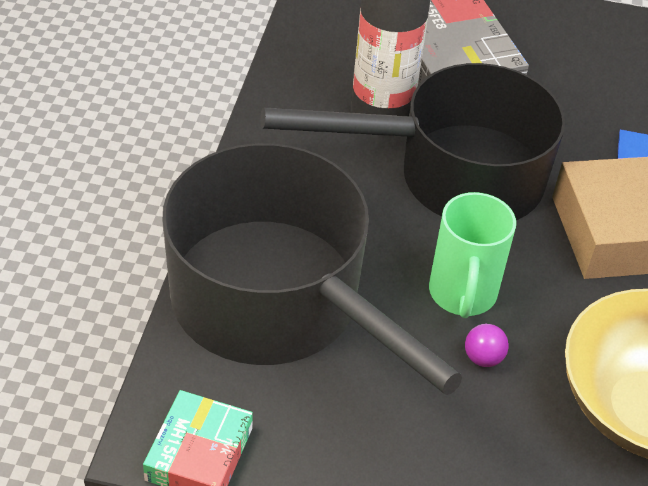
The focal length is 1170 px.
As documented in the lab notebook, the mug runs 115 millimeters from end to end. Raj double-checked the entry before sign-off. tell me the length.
115 millimeters.
